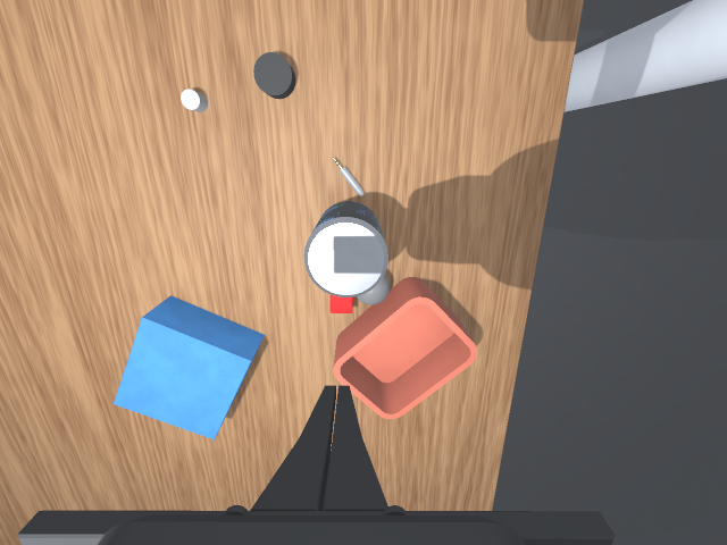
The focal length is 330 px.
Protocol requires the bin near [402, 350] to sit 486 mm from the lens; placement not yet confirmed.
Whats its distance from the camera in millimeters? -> 442
